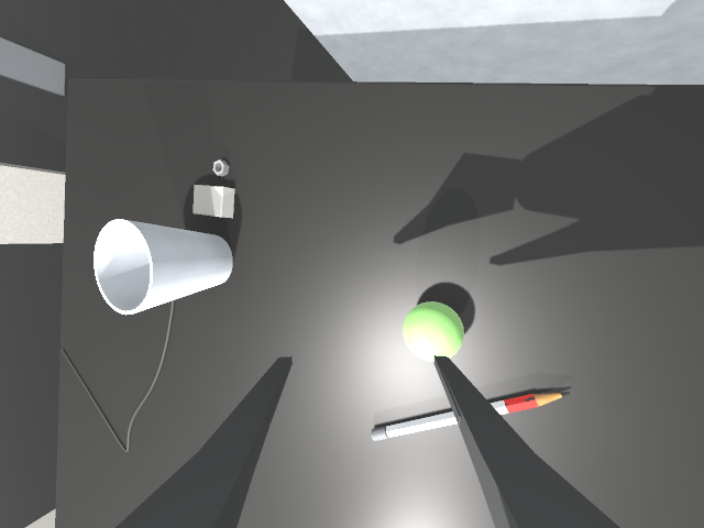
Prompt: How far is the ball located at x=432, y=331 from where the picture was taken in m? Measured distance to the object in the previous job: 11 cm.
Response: 0.188 m

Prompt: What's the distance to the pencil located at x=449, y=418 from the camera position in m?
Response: 0.219 m

